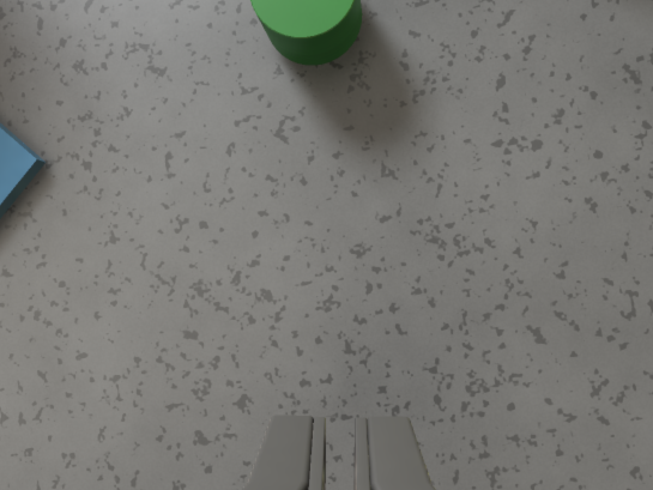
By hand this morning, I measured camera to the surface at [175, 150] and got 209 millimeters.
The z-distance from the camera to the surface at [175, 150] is 209 millimeters.
